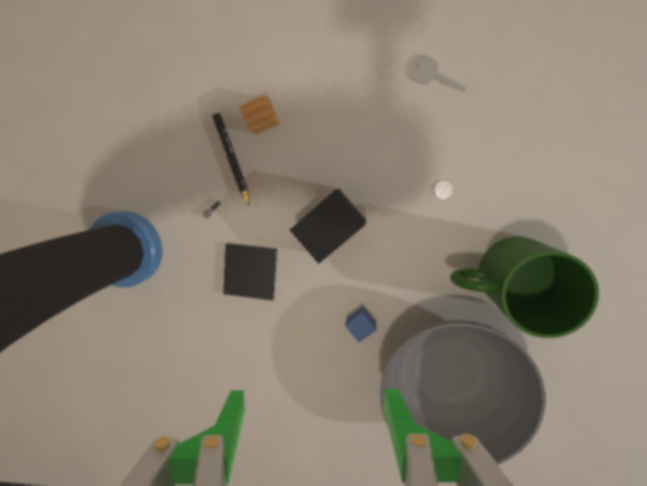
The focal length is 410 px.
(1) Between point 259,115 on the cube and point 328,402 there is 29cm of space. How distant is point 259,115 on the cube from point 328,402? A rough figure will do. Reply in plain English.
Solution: 29cm
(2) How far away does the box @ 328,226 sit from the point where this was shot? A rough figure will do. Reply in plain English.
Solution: 35cm.
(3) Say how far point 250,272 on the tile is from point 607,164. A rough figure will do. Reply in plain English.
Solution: 33cm
